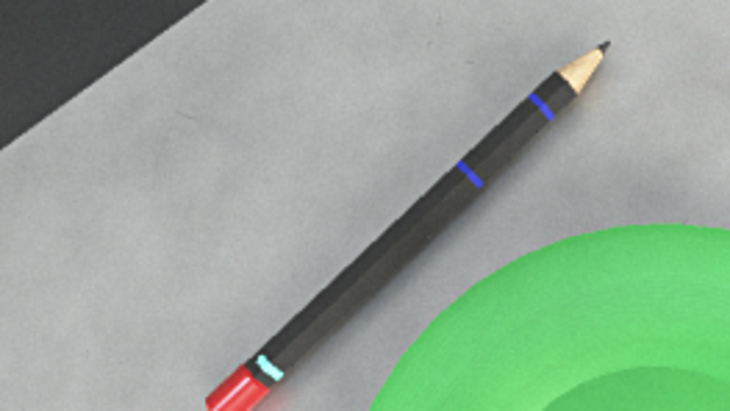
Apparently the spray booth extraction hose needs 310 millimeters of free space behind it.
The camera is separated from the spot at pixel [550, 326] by 215 millimeters.
